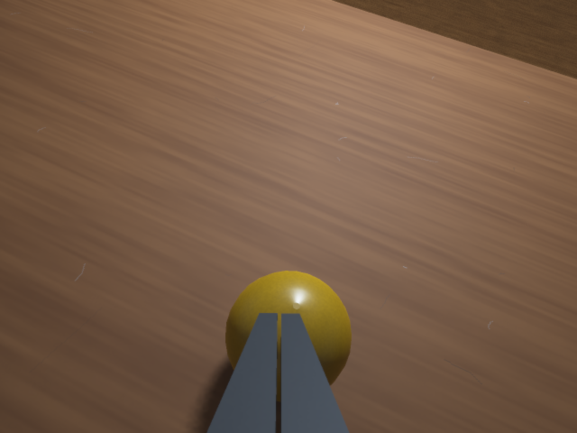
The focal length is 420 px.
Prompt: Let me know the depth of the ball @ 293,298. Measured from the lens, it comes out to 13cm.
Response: 13cm

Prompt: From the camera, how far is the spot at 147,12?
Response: ~30.6cm

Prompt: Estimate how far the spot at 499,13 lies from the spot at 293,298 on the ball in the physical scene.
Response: ~258.1cm

